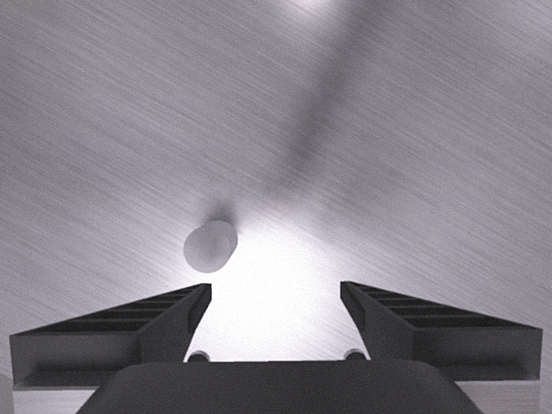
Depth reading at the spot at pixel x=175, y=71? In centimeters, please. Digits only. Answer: 17.4
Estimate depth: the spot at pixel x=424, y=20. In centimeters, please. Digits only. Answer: 17.2
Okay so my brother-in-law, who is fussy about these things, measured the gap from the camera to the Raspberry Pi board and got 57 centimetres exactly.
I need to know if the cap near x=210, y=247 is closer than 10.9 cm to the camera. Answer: Nope.
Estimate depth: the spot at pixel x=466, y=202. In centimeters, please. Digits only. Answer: 18
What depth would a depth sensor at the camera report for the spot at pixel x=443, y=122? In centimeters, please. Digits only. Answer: 17.6
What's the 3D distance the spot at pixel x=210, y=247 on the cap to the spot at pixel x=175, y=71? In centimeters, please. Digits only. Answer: 11.4
